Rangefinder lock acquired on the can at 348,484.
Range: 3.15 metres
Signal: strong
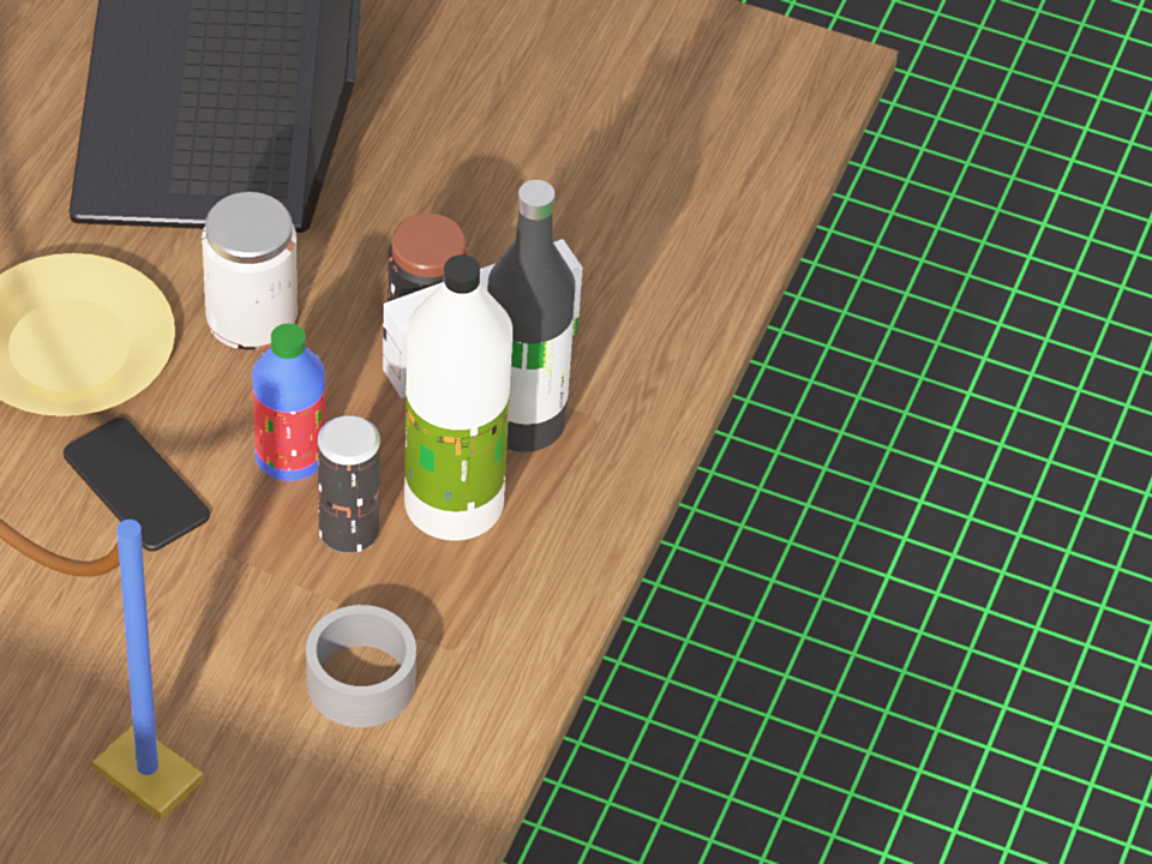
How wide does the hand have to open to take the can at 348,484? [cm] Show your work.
Depth = 315.0 cm (given)
Endpoints: (318, 484), (378, 484)
Span in pixels = 378 - 318 = 60 px
Focal length ~ 3670 px
Actual span = depth * span in pixels / focal length = 315.0 * 60 / 3670 = 5.1 cm
